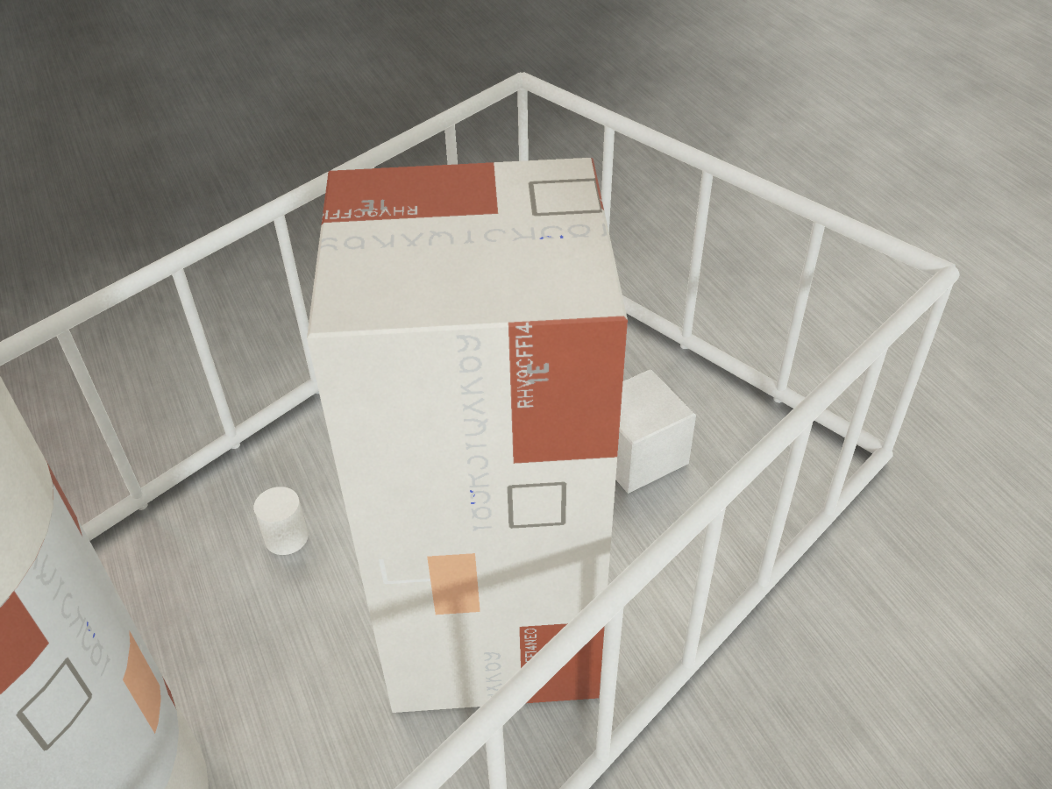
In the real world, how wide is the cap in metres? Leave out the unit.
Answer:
0.018
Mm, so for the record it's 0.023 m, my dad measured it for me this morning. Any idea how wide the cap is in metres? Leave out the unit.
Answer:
0.023
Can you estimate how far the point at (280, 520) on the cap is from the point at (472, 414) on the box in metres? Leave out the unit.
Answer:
0.227
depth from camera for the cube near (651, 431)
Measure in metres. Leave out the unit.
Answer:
0.548
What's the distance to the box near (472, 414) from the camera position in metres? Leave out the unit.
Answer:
0.338
